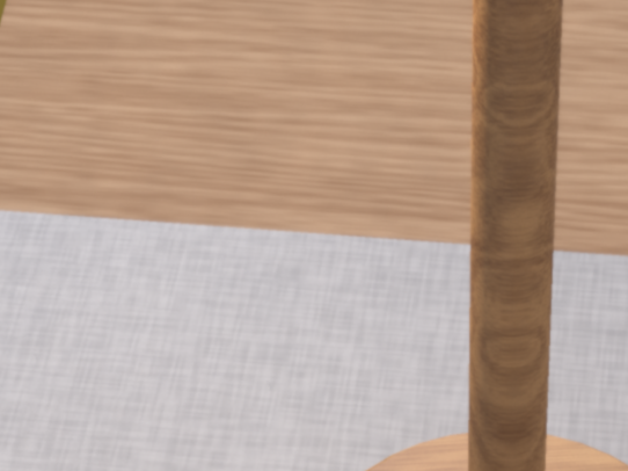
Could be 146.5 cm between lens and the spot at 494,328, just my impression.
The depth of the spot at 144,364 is 101.2 cm.
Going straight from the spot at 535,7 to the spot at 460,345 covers 28.4 cm.
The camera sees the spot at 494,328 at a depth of 82.8 cm.
